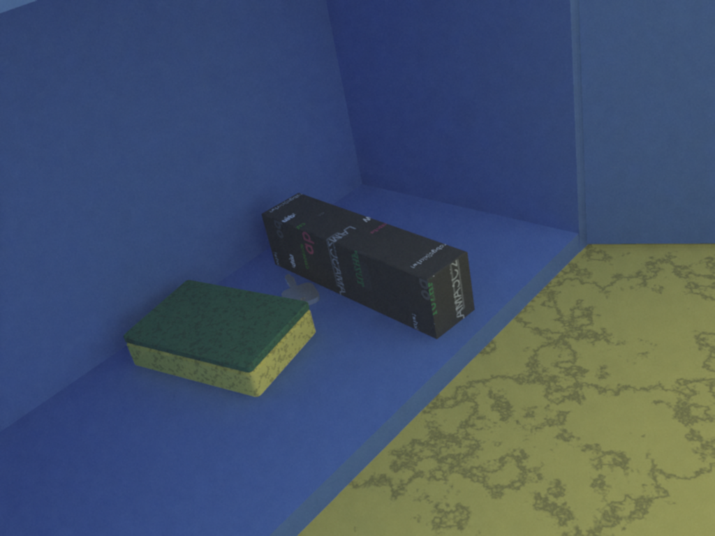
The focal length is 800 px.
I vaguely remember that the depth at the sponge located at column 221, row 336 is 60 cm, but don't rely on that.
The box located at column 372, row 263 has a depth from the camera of 53.8 cm.
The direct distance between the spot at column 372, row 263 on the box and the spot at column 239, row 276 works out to 14.7 cm.
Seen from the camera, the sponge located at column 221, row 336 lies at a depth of 52.7 cm.
